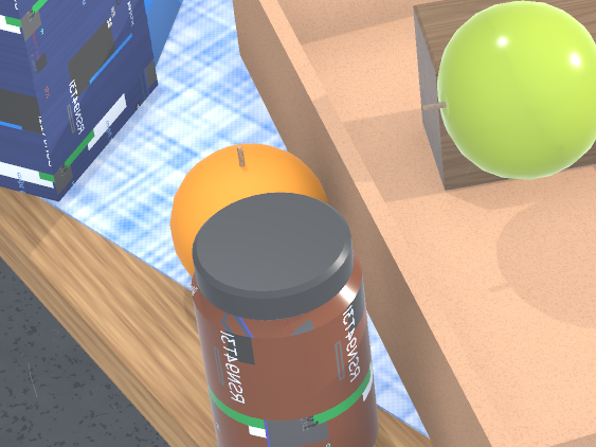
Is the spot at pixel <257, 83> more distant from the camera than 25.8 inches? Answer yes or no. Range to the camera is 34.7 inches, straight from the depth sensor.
Yes.
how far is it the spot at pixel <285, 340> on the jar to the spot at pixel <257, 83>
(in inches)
Straight line: 8.4 inches.
